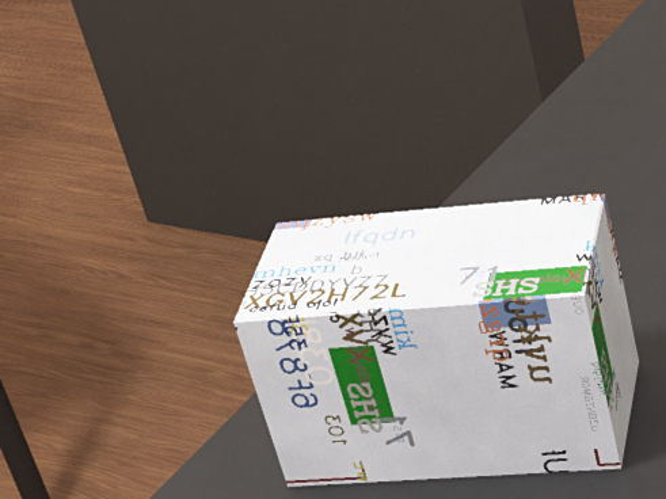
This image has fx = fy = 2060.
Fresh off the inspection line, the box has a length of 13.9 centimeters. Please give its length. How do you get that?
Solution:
Physical span ≈ 13.9 cm (from the question)
No estimate is needed, so the answer is 13.9 cm.
